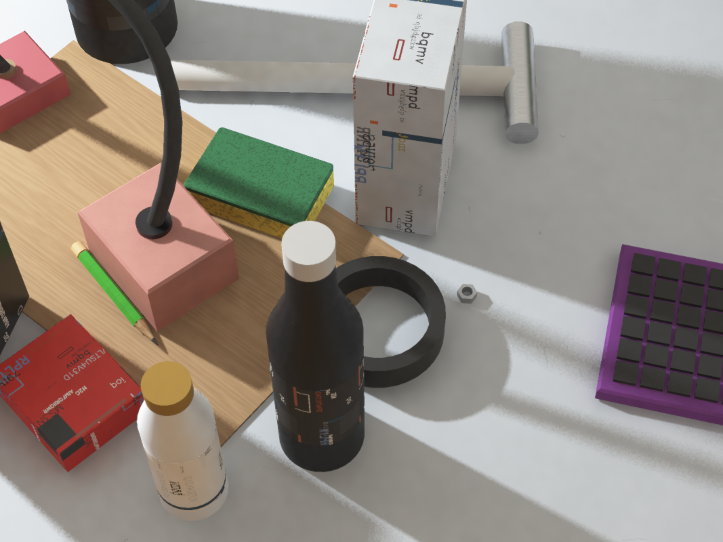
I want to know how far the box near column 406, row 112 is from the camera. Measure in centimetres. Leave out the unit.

91.8

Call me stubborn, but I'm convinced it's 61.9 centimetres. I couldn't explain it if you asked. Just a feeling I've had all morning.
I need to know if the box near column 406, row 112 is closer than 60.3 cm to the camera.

No

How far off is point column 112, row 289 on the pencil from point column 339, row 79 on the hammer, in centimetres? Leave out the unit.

25.8

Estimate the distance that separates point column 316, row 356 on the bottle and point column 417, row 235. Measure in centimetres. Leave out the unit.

25.5

